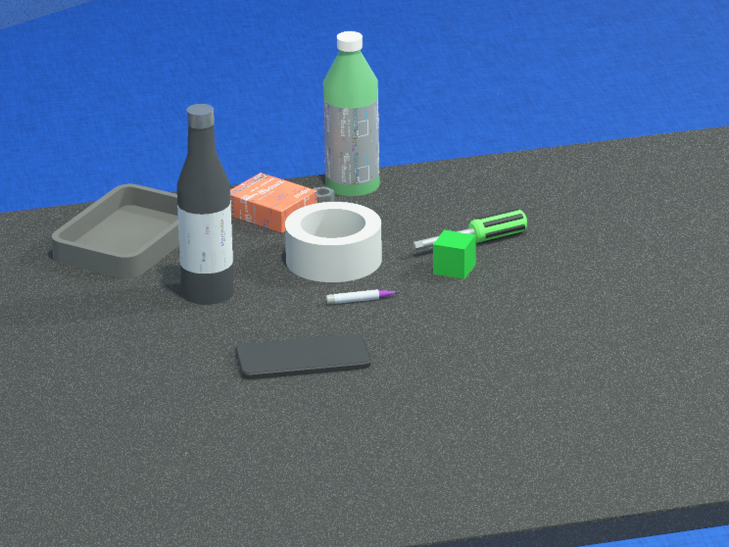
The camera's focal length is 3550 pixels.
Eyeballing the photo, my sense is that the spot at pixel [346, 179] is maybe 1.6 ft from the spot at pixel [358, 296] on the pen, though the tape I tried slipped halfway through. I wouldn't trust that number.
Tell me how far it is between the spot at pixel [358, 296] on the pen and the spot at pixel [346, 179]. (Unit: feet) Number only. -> 0.9
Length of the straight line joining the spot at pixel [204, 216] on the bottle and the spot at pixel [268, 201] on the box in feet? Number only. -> 0.8
